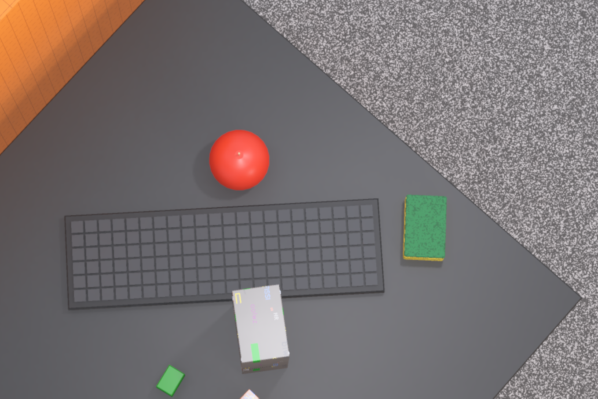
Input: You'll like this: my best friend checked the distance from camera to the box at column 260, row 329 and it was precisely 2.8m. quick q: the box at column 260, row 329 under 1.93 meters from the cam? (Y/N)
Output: N
